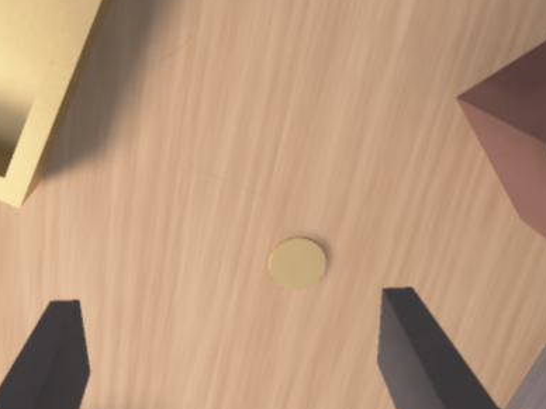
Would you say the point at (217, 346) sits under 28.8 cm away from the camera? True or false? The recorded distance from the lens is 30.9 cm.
False
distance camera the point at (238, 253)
29.2 cm
